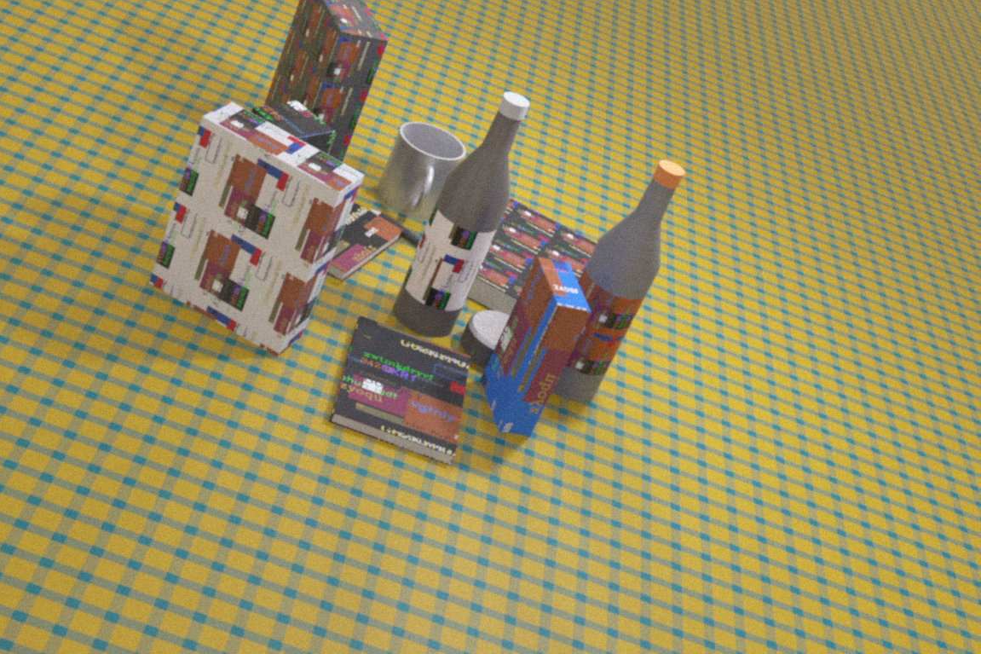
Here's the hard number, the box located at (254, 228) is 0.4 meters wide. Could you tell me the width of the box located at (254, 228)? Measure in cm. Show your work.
Physical size = 40.0 cm, as given
There's nothing to calculate: the width is 40.0 cm.
